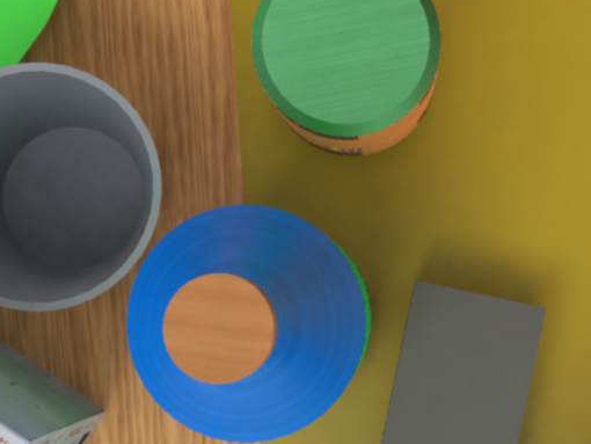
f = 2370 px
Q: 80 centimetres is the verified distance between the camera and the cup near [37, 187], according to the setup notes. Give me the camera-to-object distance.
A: You said it's 80 centimetres.
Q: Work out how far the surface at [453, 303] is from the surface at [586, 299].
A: 5.7 centimetres
